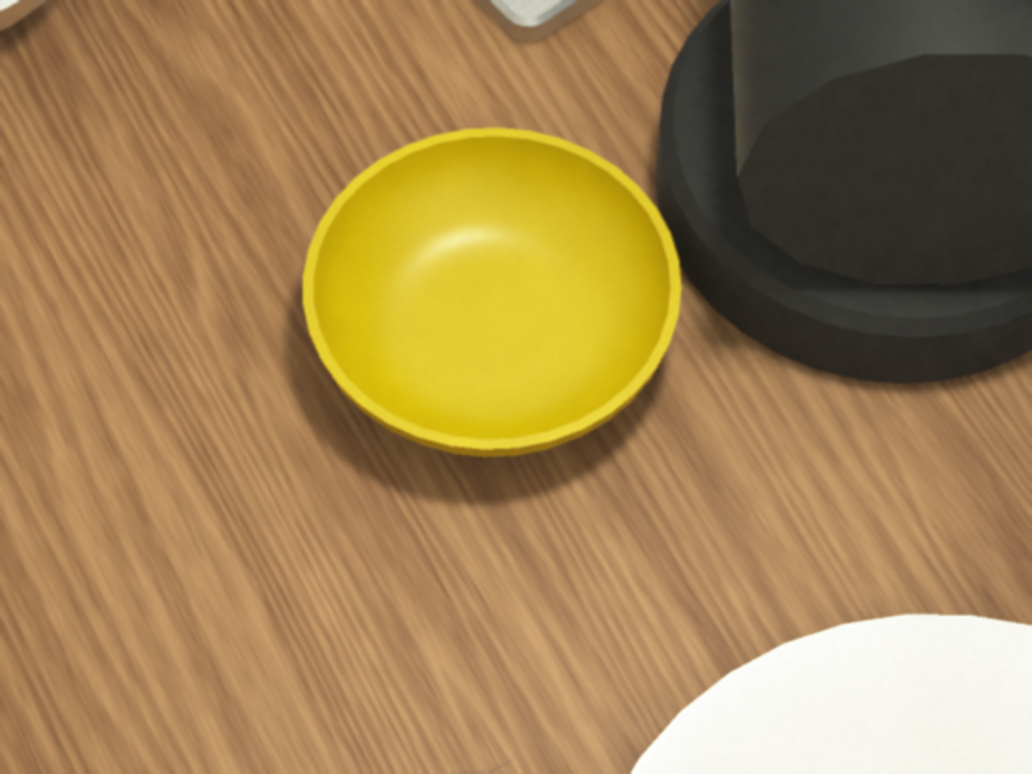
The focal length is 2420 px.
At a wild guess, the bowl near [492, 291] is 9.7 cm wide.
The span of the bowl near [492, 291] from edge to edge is 10.9 cm.
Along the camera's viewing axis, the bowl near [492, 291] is 73.4 cm out.
